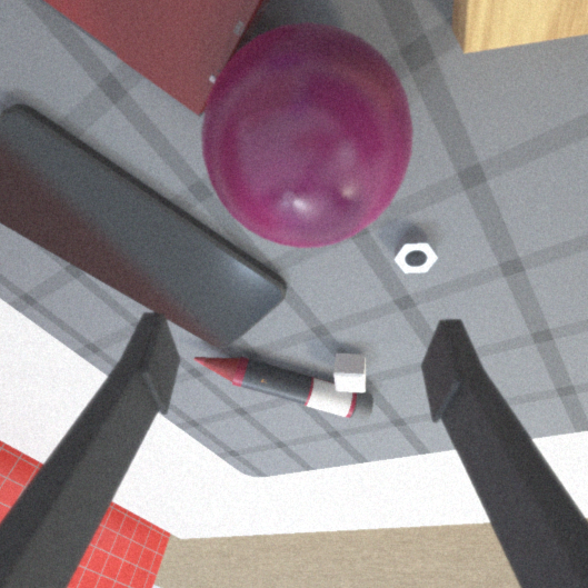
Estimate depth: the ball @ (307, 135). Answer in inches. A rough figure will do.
4 inches
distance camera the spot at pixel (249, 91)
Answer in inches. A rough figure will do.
4 inches
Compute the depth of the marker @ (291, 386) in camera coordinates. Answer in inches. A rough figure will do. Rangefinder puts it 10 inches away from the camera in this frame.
10 inches
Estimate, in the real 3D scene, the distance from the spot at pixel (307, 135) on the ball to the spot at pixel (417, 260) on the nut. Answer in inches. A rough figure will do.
4 inches
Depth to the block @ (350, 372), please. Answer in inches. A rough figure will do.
9 inches
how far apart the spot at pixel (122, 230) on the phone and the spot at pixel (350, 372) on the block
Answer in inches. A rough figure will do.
5 inches
